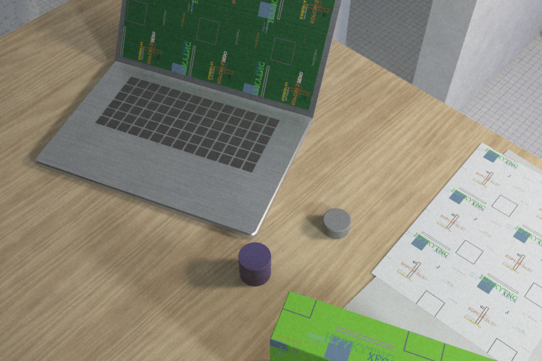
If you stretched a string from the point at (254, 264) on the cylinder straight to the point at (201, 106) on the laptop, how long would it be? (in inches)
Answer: about 12.4 inches
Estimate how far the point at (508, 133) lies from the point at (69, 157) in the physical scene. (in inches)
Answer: about 53.2 inches
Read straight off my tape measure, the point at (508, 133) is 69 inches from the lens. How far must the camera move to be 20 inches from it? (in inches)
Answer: 49 inches
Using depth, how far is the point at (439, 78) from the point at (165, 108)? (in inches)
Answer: about 35.6 inches
